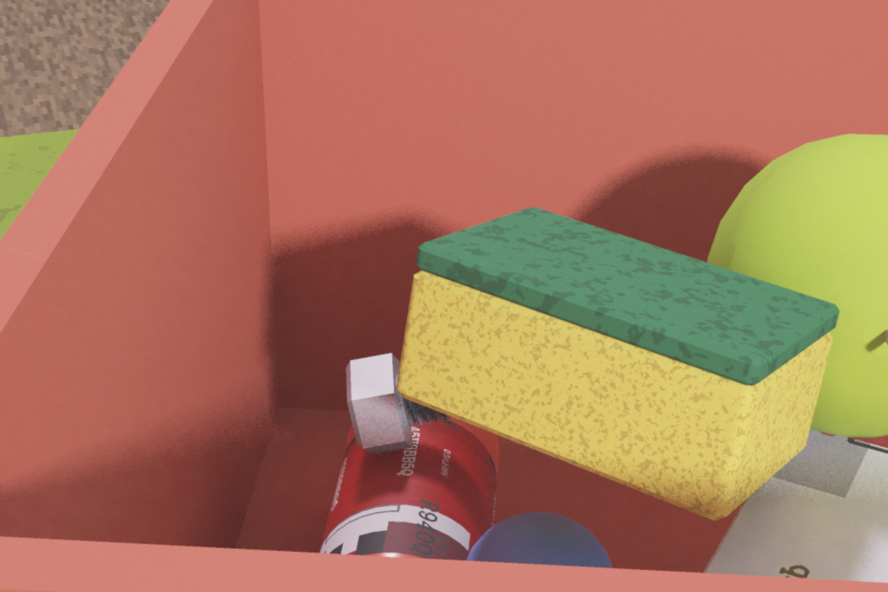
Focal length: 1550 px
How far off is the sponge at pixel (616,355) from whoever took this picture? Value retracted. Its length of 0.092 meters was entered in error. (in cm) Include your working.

Actual span ≈ 9.9 cm
Endpoints: (411, 294), (810, 423)
Apparent span = √((810 - 411)² + (423 - 294)²) = 419 px
Depth = focal length × actual span / apparent span = 1550 × 9.9 / 419 = 36.6 cm
